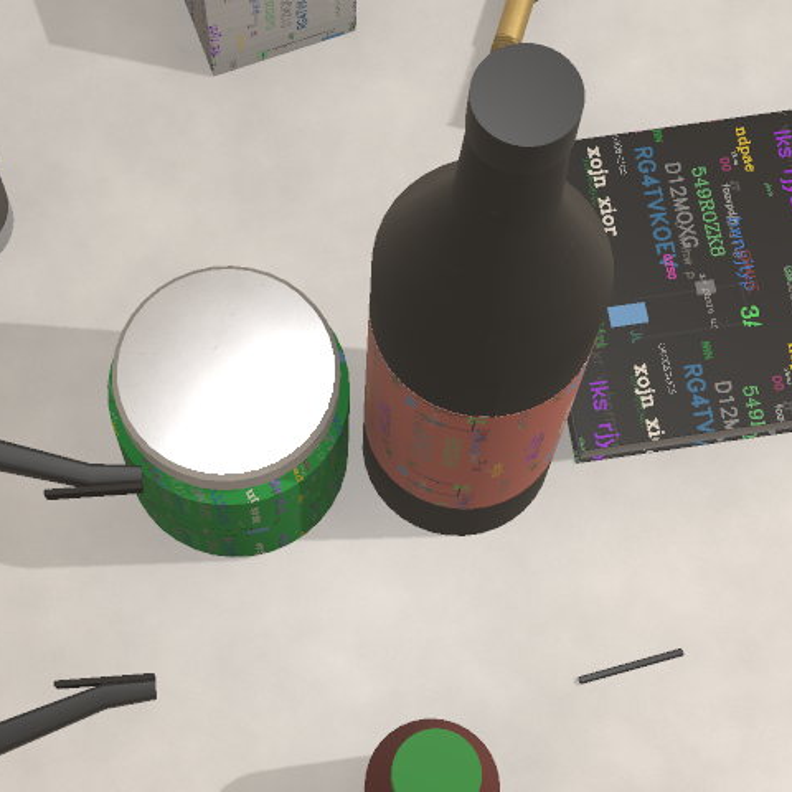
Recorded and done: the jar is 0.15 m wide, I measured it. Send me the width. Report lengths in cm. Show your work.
Physical size ≈ 15.0 cm (given)
Answer: 15.0 cm
